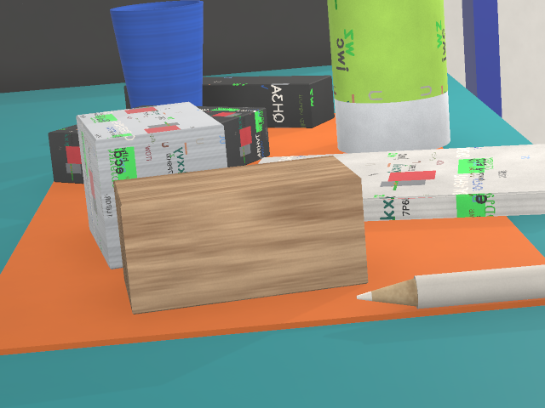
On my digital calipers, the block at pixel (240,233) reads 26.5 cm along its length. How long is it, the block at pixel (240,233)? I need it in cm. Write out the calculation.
Physical size ≈ 26.5 cm (from the question)
Answer: 26.5 cm
